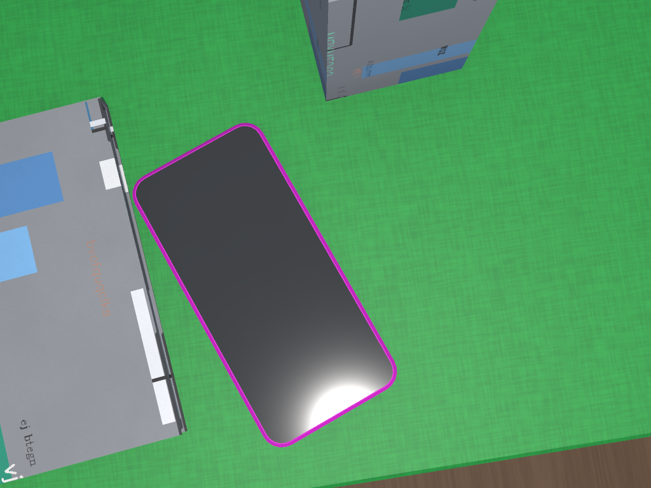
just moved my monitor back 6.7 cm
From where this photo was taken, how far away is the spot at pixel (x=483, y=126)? 39.5 cm
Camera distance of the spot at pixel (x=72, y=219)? 37.3 cm
